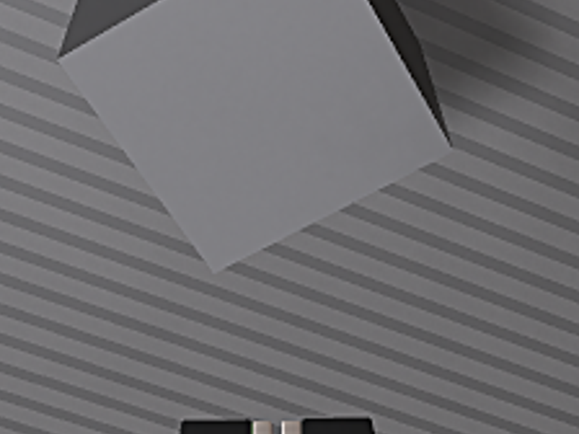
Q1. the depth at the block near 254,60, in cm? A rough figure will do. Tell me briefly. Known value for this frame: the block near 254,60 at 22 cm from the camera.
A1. That's given as 22 cm.

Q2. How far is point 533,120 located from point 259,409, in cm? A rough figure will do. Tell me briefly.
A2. It comes to 11 cm.

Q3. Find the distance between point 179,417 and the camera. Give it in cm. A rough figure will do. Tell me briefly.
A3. Depth: 33 cm.

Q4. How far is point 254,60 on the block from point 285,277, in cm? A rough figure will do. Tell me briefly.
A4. Straight line: 10 cm.

